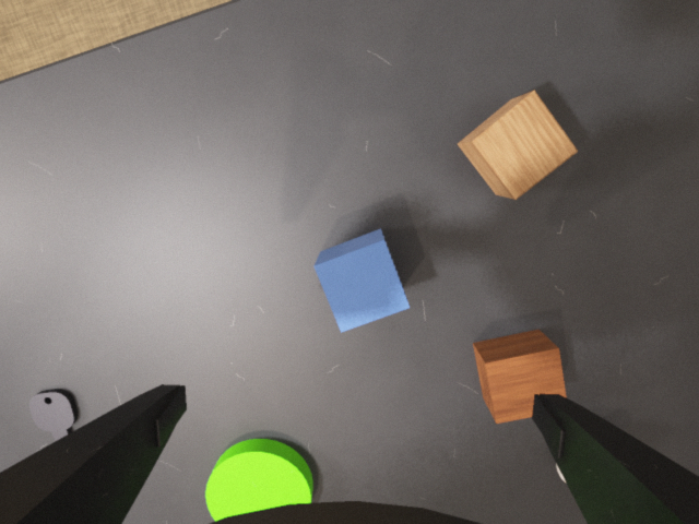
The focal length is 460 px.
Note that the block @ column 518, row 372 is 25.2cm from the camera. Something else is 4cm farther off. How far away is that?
Going by the figure you gave, it's 29.2cm.
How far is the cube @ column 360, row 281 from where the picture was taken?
The depth is 23.3cm.
